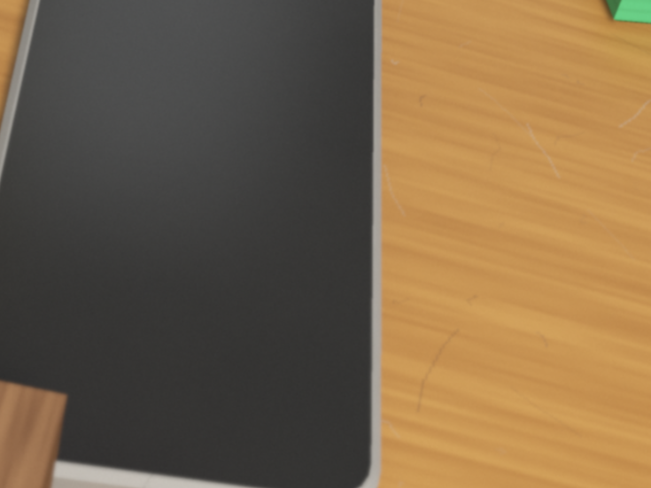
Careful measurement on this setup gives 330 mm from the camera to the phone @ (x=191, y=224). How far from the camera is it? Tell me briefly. The answer is 330 mm.
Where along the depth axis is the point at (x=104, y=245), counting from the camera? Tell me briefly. It's 322 mm away.
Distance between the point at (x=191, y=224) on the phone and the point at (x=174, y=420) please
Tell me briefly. It comes to 46 mm.
